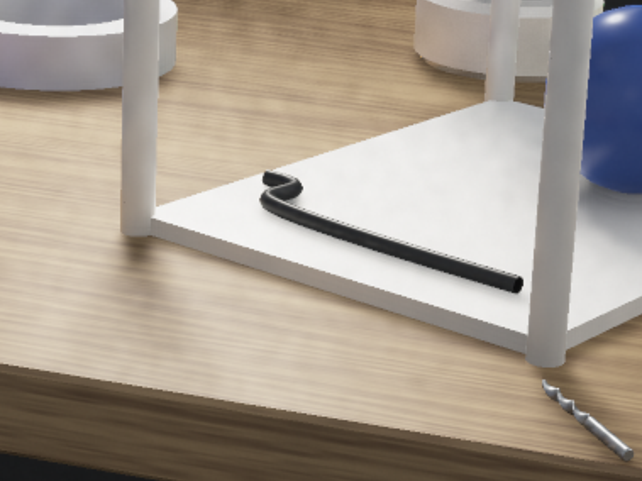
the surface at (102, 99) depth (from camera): 102 cm
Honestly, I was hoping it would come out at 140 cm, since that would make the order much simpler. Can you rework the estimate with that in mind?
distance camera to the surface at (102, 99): 102 cm
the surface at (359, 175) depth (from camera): 91 cm
